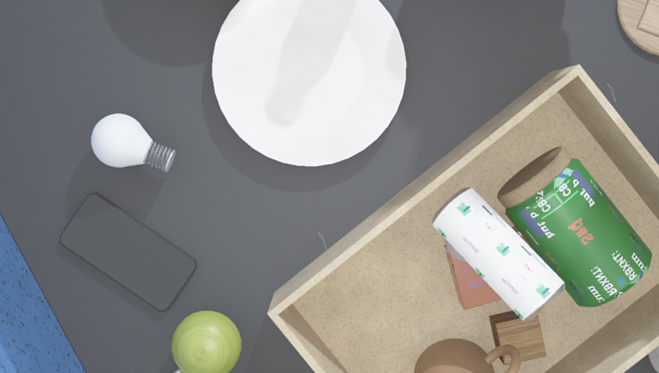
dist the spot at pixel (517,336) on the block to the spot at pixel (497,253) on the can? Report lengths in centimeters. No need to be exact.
14
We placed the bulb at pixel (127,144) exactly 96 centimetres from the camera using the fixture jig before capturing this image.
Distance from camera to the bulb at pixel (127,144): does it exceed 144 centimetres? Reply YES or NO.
NO
